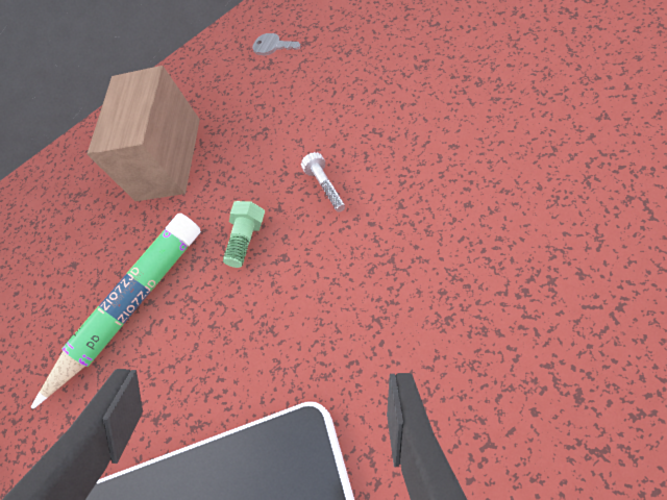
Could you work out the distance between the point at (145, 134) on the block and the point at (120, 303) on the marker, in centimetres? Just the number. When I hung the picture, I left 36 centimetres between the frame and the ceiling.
9.9
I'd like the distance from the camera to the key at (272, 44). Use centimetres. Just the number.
39.6
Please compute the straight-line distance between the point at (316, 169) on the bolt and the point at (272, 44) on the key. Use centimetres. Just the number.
13.8
